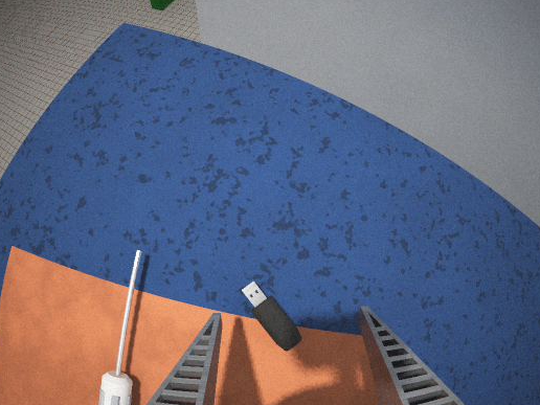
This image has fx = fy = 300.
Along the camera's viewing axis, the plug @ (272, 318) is 0.147 m out.
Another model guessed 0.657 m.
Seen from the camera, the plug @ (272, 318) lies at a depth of 0.147 m.
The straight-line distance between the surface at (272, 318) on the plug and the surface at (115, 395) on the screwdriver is 0.096 m.
